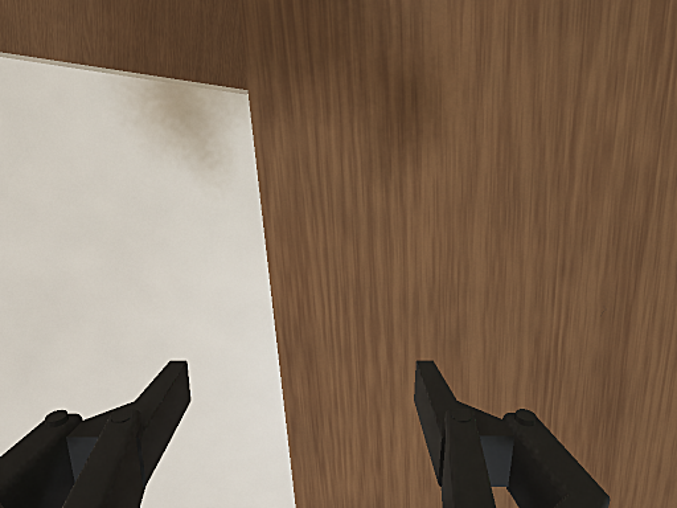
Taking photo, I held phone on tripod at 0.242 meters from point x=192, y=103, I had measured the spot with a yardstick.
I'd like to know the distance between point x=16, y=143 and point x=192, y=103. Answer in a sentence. From point x=16, y=143 to point x=192, y=103 it is 0.099 meters.
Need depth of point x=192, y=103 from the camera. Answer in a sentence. Measured from the camera, point x=192, y=103 is 0.242 meters away.
